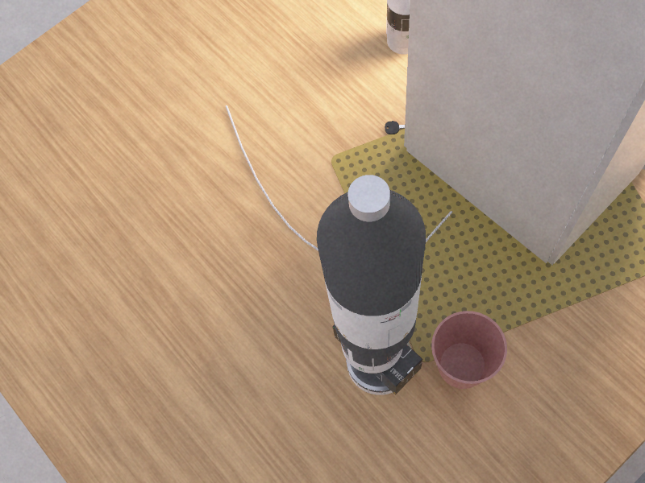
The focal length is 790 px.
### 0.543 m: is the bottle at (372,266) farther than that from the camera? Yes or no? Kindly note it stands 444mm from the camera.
no

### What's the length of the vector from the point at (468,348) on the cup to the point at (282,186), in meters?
0.258 m

